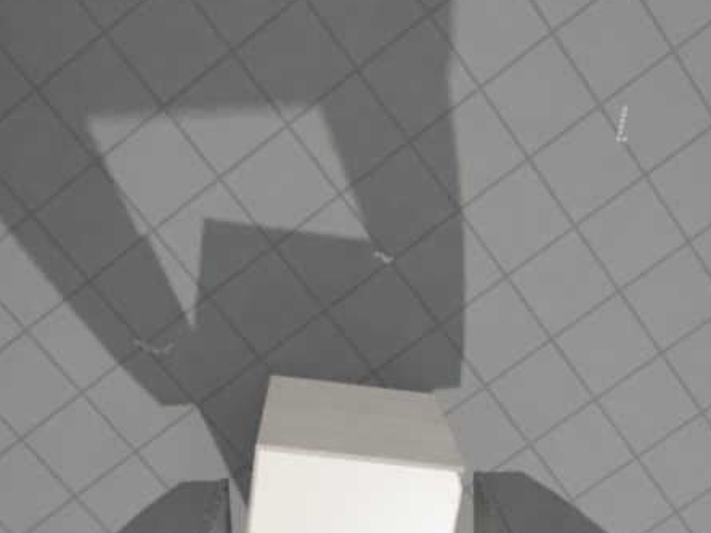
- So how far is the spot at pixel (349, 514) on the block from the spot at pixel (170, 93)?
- I get 7.6 cm.
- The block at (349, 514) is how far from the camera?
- 10.4 cm.
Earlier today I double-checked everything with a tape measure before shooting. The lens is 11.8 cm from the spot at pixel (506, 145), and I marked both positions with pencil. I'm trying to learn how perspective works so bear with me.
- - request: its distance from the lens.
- According to the information above, 11.8 cm.
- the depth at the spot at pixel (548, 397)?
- 12.7 cm.
